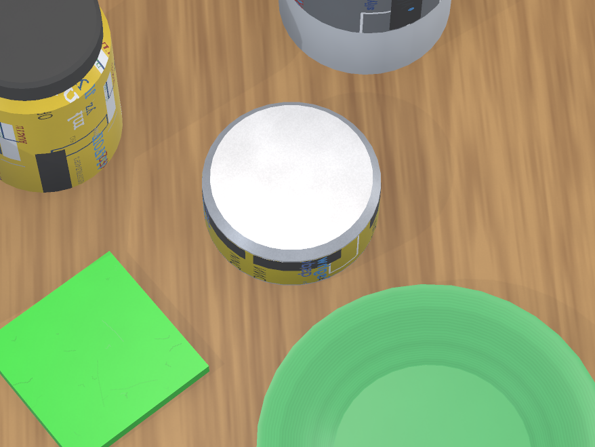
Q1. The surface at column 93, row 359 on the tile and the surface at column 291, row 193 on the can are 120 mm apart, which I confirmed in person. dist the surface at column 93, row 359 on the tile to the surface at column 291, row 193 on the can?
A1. 120 mm

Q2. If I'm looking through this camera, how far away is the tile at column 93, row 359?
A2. 999 mm

